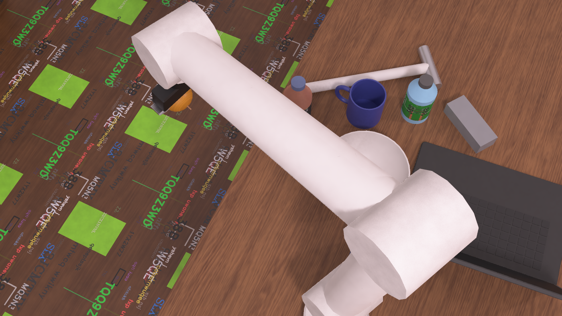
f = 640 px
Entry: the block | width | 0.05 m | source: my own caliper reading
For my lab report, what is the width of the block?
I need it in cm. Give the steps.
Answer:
Actual size = 5.0 cm (given)
No estimate is needed, so the answer is 5.0 cm.
